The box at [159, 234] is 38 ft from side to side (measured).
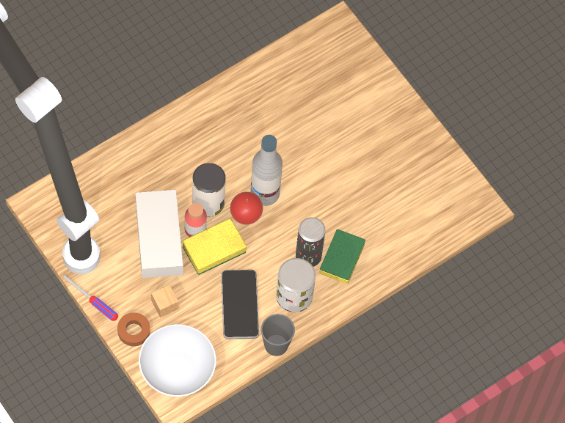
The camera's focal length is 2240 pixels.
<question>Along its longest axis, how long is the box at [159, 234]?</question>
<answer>Around 0.6 ft.</answer>
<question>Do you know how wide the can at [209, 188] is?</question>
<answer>Around 0.2 ft.</answer>
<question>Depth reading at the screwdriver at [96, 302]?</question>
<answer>Around 14.6 ft.</answer>
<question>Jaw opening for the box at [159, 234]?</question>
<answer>About 0.3 ft, going by the photo. Is 38 ft a typo?</answer>
